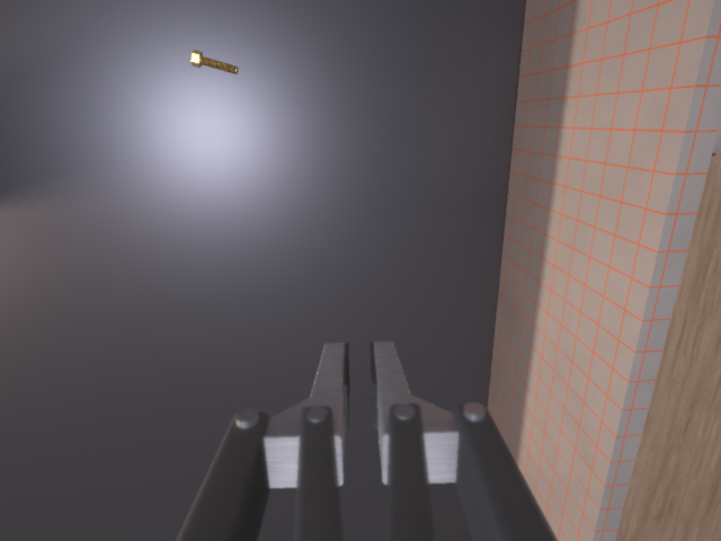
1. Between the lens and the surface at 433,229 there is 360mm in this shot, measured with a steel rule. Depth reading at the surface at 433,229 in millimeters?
360
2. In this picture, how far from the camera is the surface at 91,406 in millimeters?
388
